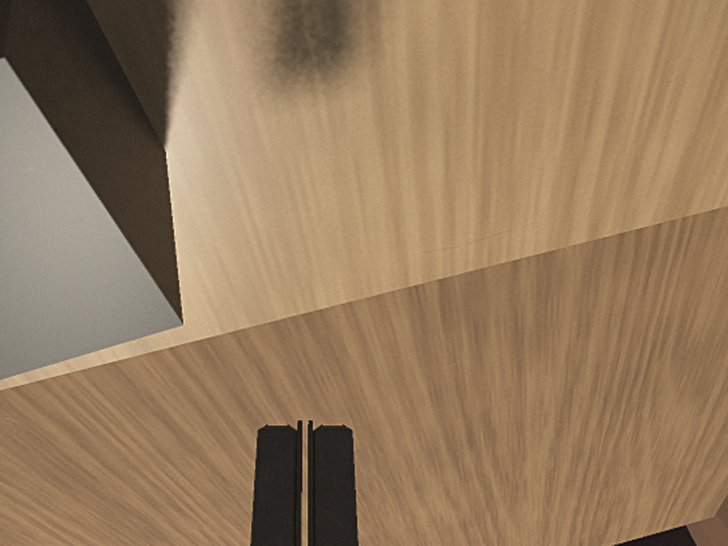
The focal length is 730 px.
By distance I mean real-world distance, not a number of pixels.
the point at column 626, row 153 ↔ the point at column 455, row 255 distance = 1.9 inches.
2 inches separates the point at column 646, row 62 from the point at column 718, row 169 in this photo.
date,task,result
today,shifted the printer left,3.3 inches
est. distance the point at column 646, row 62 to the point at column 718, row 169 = 2 inches.
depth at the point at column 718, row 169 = 7.8 inches.
